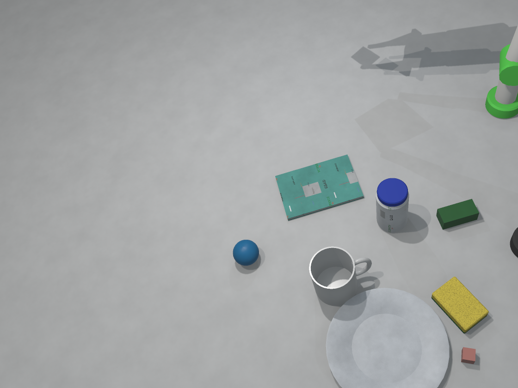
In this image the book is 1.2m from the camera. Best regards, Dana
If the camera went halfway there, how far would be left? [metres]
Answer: 0.6m.
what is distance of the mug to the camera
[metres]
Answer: ~1.09m.
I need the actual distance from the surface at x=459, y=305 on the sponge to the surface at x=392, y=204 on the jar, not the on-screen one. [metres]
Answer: ~0.23m.
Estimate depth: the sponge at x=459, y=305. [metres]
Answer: ~1m.
